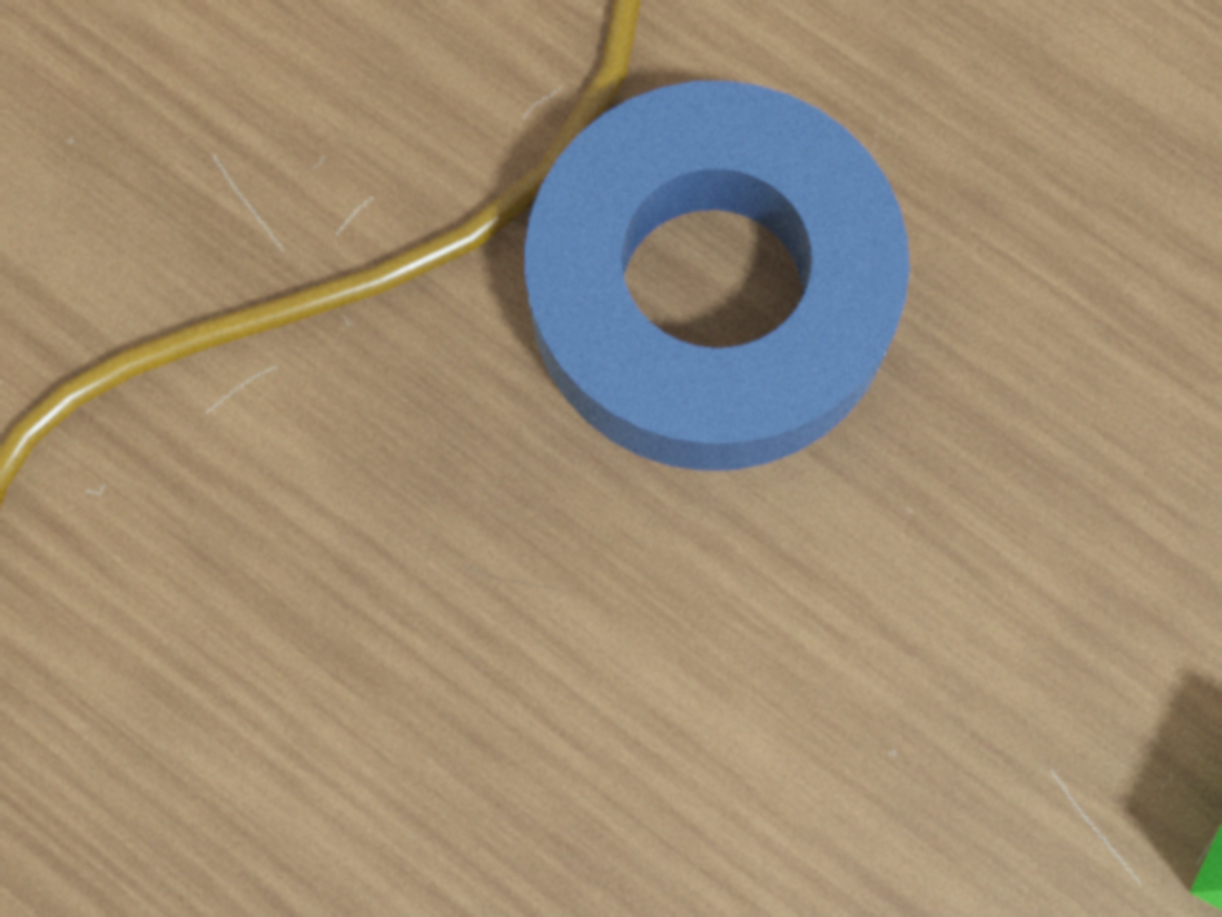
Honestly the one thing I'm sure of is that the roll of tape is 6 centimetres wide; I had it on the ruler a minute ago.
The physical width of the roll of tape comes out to 6 centimetres.
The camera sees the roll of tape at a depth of 30 centimetres.
